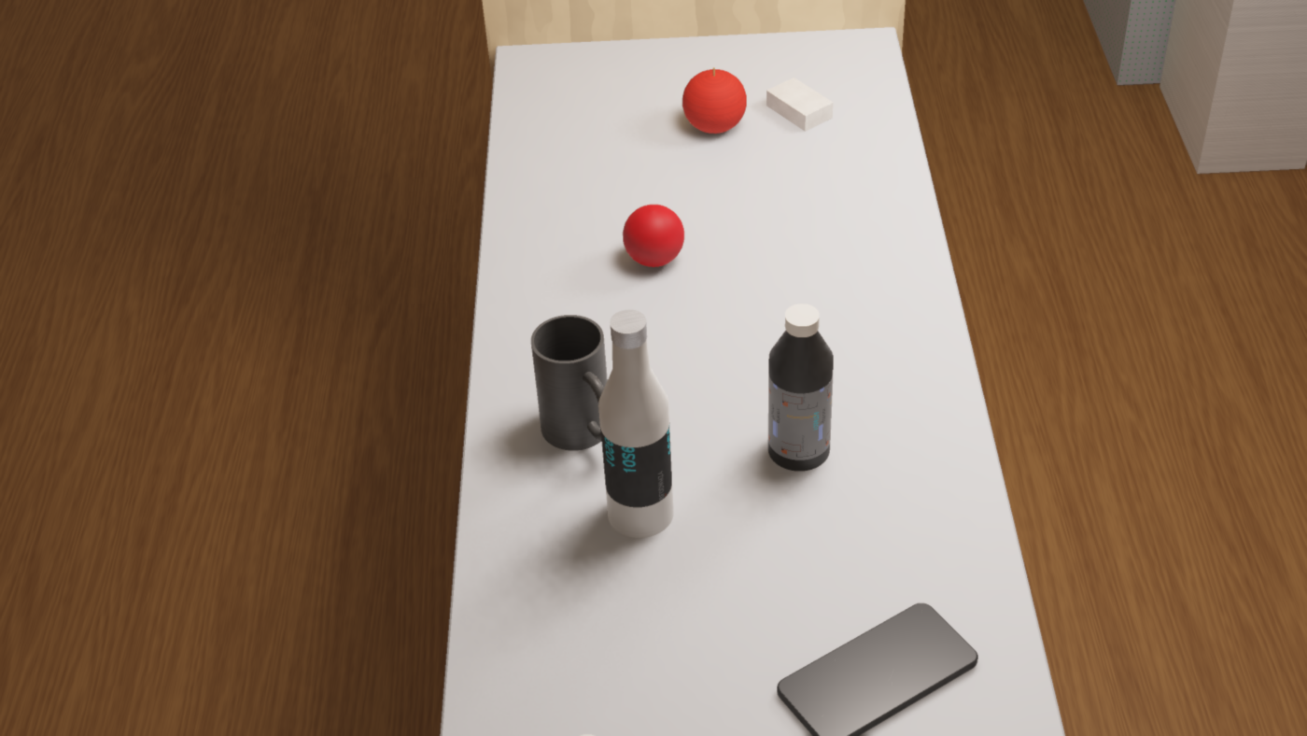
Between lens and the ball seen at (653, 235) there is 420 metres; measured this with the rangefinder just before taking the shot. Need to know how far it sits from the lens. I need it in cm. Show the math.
420 metres can't be right, so I'll go by the picture.
Real size ≈ 6.5 cm
Endpoints: (631, 257), (675, 213)
Size in the image = √((675 - 631)² + (257 - 213)²) = 62 px
Focal length ≈ 1730 px
Depth = focal length · real size / size in the image = 1730 · 6.5 / 62 = 181.4 cm
